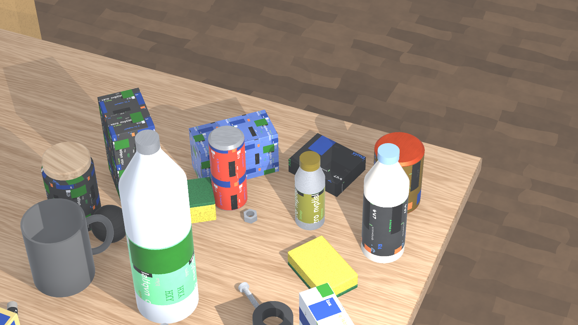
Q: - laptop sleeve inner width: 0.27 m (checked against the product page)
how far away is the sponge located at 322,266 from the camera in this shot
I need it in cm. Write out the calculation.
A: True size ≈ 6.6 cm
Edge pixels: (305, 284), (339, 254)
Size in pixels = √((339 - 305)² + (284 - 254)²) = 45 px
Focal length ≈ 1200 px
Distance = focal length · true size / size in pixels = 1200 · 6.6 / 45 = 176.0 cm
